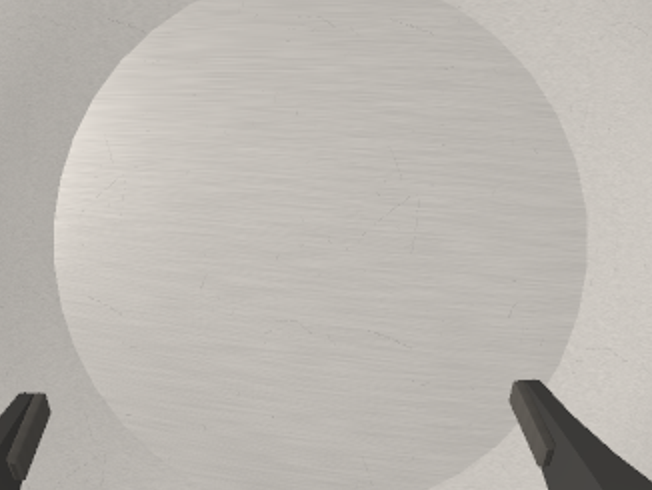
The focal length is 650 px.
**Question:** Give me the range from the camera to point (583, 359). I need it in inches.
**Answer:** 6.3 inches

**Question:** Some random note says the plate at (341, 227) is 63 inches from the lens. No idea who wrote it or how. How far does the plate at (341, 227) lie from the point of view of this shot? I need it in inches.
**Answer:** 6.8 inches

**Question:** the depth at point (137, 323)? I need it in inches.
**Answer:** 7.2 inches

